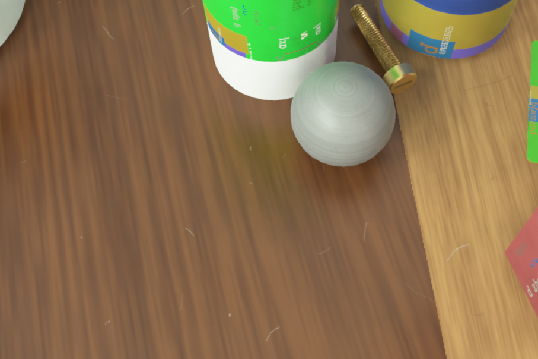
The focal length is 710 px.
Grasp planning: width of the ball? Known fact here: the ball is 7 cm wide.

7 cm.

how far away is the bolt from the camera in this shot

54 cm.

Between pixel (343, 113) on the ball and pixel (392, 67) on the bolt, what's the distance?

9 cm.

